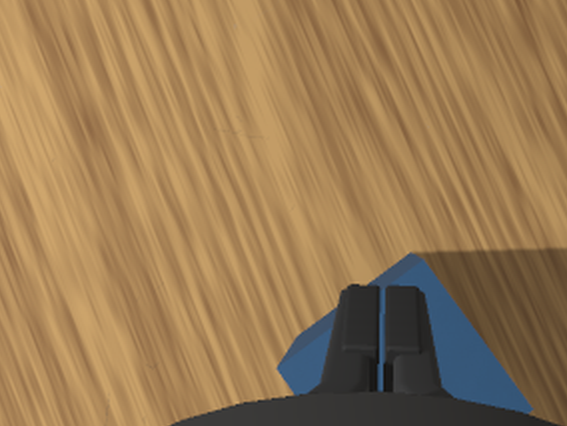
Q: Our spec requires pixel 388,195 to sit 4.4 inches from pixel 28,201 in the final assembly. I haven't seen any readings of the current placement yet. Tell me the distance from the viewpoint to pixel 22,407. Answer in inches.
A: Somewhere near 11 inches.
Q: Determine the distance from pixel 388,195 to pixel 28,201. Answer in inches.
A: My estimate is 6.1 inches.
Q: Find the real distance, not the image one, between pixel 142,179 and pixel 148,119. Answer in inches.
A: Roughly 1 inch.
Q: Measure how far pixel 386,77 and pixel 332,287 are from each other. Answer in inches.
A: Around 3.7 inches.
